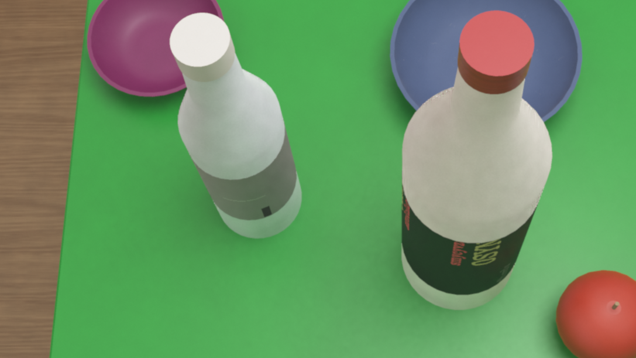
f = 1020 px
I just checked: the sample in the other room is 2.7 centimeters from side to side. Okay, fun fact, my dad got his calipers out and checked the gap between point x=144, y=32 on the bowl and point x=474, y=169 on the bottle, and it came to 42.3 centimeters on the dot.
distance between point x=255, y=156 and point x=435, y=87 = 23.2 centimeters
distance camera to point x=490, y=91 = 48.4 centimeters
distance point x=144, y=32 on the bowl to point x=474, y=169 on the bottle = 42.3 centimeters
